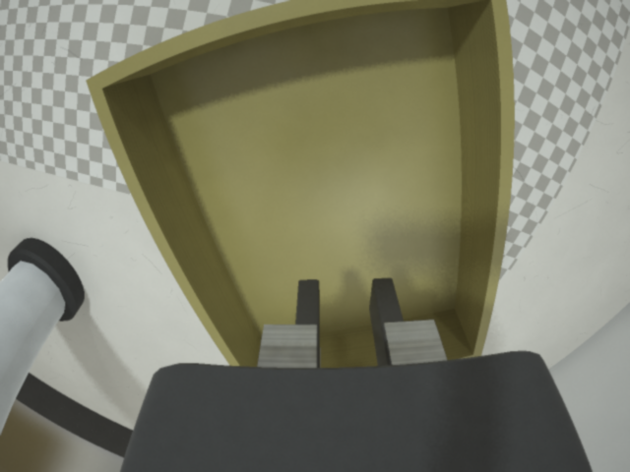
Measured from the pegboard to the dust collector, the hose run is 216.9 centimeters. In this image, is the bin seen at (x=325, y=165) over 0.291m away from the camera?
no
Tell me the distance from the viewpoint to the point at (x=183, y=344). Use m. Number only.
0.287
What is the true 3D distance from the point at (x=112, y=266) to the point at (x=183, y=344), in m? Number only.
0.104
